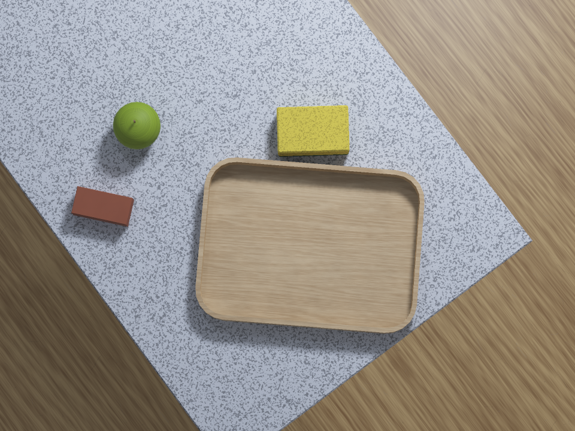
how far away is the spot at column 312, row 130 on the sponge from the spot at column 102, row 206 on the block 31 centimeters
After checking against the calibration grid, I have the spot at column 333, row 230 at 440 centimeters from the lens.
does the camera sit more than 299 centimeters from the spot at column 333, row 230 Yes
